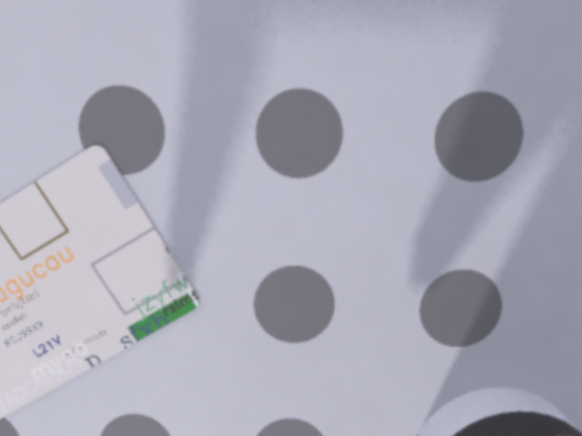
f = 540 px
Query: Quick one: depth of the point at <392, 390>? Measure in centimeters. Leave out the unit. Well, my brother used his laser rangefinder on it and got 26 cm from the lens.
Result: 26
